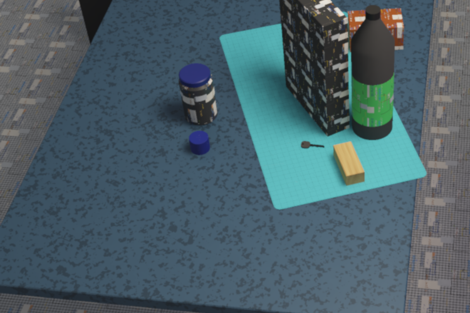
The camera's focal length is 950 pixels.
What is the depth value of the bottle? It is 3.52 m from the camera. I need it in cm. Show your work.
Distance from the camera = 352.0 cm (from the question)
So the depth is 352.0 cm.
